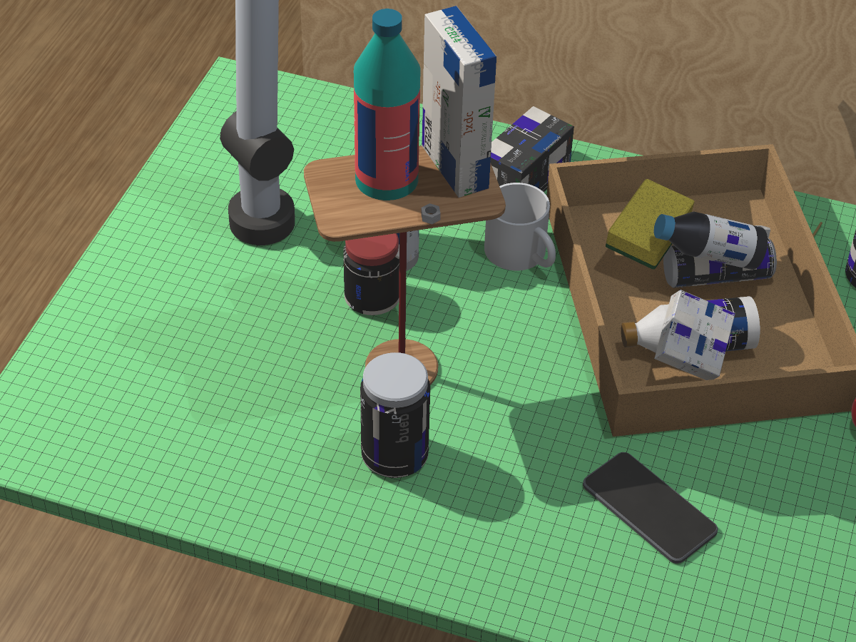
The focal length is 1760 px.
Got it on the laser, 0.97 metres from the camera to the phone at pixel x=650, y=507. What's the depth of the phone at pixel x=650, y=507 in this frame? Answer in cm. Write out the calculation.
Depth = 97.0 cm, as given
There's nothing to calculate: the depth is 97.0 cm.
